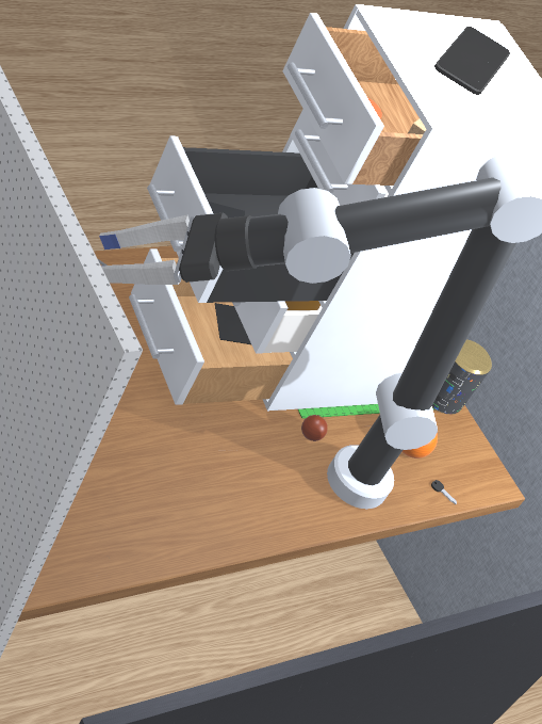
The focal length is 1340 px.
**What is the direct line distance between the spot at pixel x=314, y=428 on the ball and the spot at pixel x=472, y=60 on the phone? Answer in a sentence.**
The vector from the spot at pixel x=314, y=428 on the ball to the spot at pixel x=472, y=60 on the phone has a length of 0.58 m.

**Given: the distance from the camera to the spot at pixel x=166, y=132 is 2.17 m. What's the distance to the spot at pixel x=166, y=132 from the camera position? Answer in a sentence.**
The camera is separated from the spot at pixel x=166, y=132 by 2.17 m.

